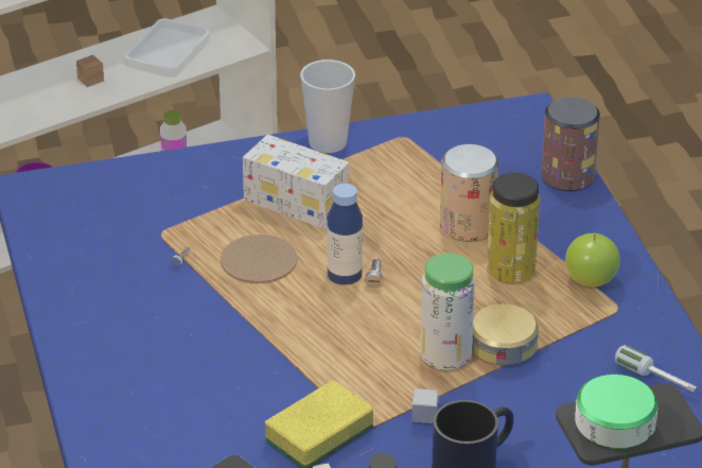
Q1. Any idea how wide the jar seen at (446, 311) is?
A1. 6 cm

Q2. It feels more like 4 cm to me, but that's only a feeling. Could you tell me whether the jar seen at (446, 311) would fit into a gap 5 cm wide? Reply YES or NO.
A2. NO

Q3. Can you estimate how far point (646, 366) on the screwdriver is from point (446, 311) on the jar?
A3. 26 cm

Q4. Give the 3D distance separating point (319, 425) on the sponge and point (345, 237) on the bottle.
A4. 31 cm

